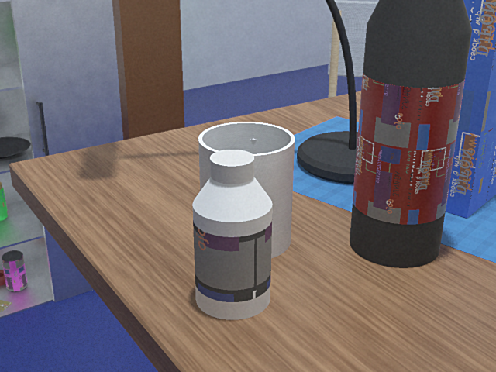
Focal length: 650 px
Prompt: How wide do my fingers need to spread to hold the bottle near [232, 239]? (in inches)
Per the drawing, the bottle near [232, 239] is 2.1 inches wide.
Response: 2.1 inches

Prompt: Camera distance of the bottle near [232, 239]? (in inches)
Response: 17.1 inches

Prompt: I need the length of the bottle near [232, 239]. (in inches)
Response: 4.7 inches

